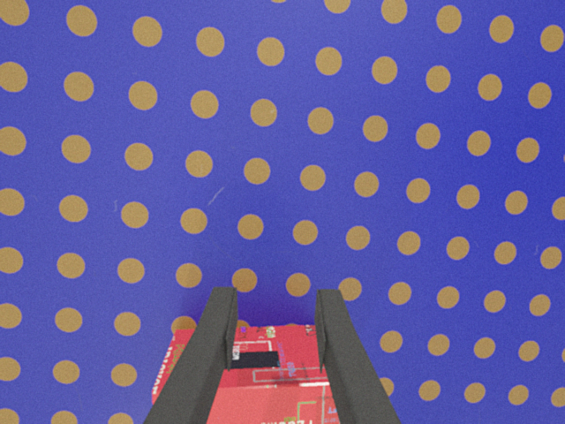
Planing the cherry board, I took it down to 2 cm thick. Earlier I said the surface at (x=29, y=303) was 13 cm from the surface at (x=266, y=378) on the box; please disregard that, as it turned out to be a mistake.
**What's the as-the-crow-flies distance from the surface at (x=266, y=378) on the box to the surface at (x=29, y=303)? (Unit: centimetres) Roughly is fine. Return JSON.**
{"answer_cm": 17}

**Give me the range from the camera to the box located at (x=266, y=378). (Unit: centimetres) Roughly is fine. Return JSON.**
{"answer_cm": 20}

